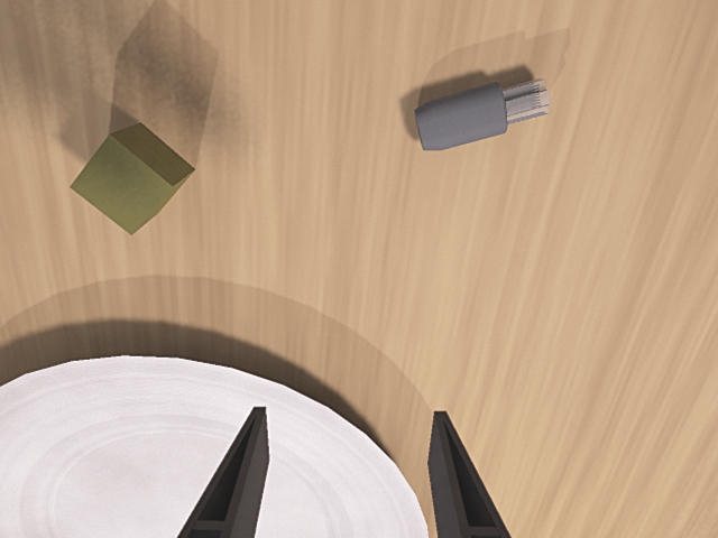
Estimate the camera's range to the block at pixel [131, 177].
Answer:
It's 166 millimeters away.
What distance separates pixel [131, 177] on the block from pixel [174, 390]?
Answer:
~100 millimeters
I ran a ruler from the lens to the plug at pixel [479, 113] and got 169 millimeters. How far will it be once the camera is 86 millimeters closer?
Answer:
That would be 83 millimeters.
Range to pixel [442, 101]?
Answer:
Depth: 170 millimeters.
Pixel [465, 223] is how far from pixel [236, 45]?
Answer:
It comes to 108 millimeters.
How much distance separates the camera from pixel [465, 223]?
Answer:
199 millimeters from the camera.
